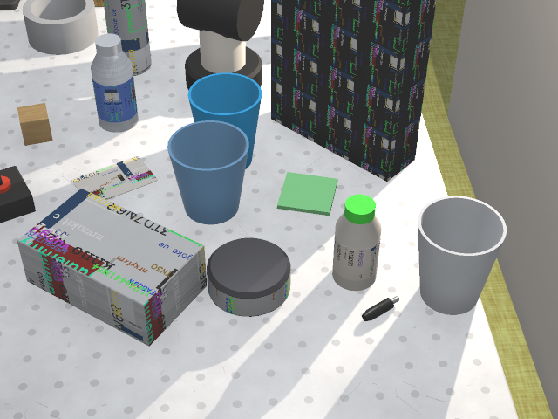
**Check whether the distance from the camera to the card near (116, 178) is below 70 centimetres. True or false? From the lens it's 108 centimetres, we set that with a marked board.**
False.

